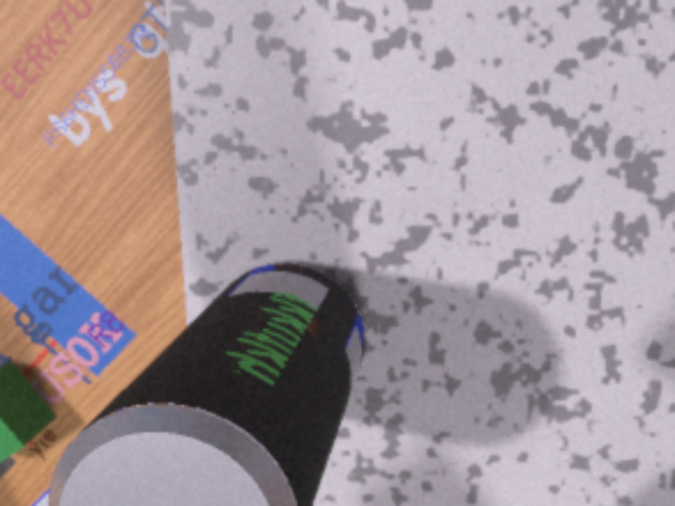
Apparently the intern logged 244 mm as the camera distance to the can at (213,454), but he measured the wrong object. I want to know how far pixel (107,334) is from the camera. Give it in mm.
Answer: The depth of pixel (107,334) is 328 mm.
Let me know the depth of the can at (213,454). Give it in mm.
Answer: Along the camera's viewing axis, the can at (213,454) is 181 mm out.
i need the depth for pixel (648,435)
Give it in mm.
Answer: In camera coordinates, pixel (648,435) has a depth of 305 mm.
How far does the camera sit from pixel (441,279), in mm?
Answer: Pixel (441,279) has a depth from the camera of 304 mm.
